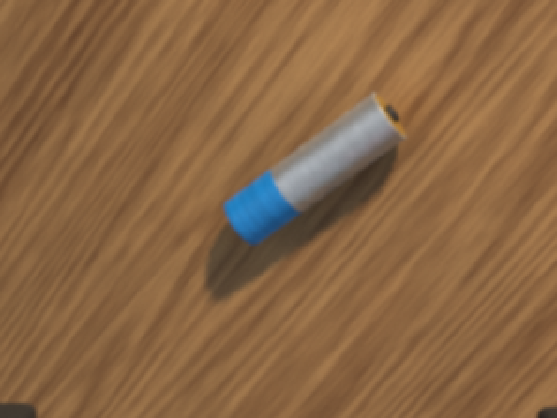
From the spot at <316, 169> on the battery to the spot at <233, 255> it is 4 centimeters.
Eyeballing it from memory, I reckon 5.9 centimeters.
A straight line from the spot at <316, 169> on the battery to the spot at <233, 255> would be 4 centimeters long.
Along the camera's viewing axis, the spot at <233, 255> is 26.2 centimeters out.
